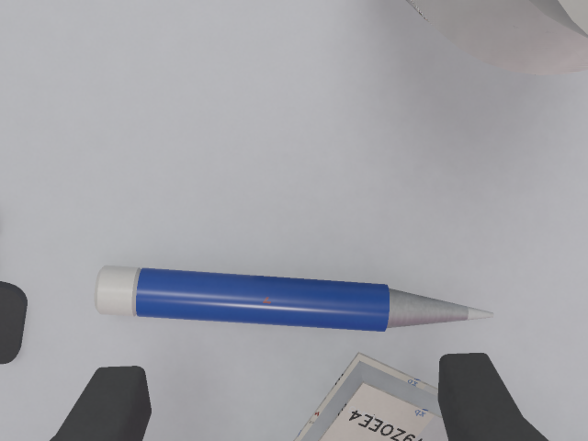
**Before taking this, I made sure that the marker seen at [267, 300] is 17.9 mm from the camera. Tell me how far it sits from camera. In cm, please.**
That 17.9 mm doesn't fit this picture. I'd estimate 17.9 cm.

